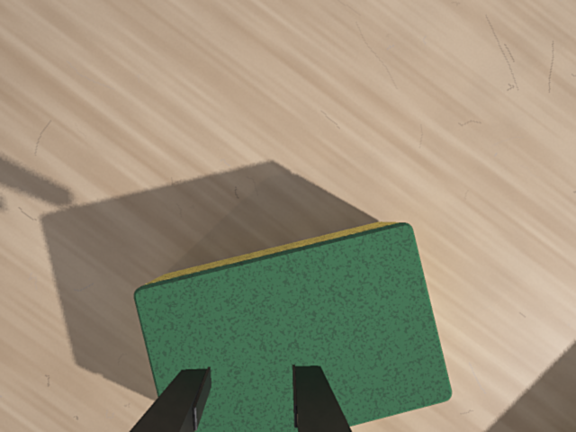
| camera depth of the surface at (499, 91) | 17.7 centimeters |
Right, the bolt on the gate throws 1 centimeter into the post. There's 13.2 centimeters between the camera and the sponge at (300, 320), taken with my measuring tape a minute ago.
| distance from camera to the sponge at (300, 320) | 13.2 centimeters |
